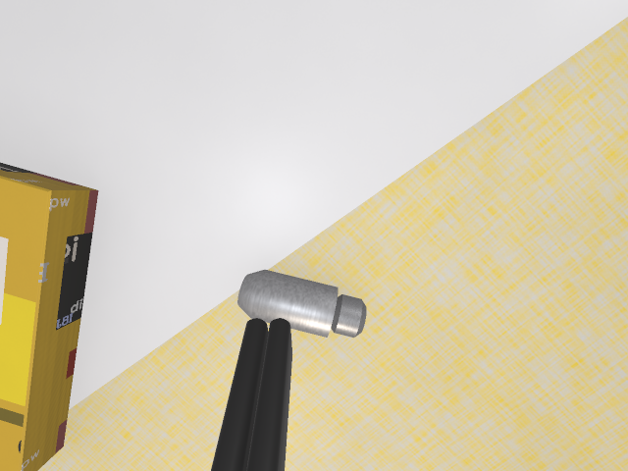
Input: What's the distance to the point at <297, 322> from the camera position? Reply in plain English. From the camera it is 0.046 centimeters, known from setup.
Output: 0.046 centimeters can't be right. It looks like about 11.9 centimeters.
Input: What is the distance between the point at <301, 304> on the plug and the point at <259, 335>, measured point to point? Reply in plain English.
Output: Looks like 3.1 centimeters.
